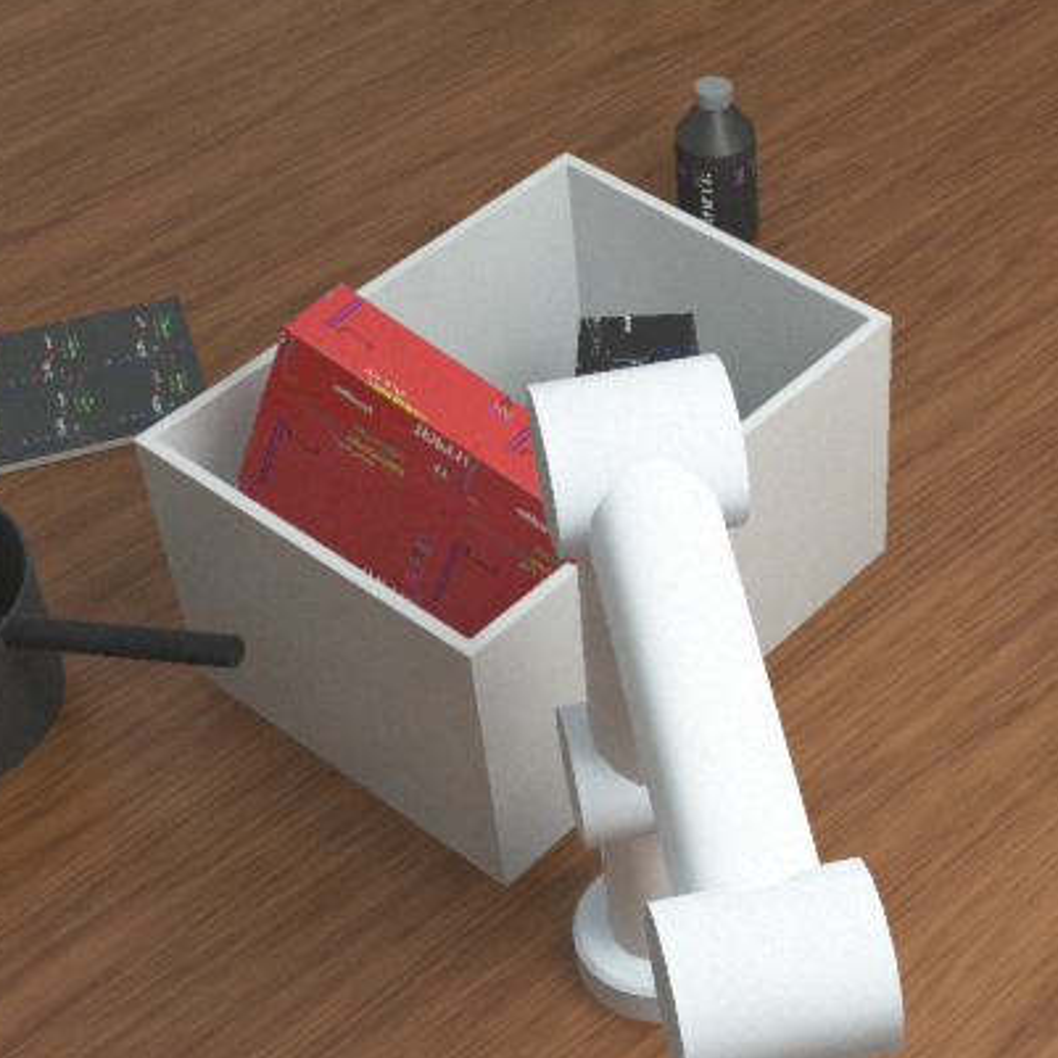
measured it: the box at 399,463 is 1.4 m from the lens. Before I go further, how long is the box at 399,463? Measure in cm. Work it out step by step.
Depth = 140.0 cm (given)
Opposite edges: (269, 373), (559, 567)
Size in the image = √((559 - 269)² + (567 - 373)²) = 349 px
Focal length ≈ 2360 px
Real size = depth · size in the image / focal length = 140.0 · 349 / 2360 = 20.7 cm
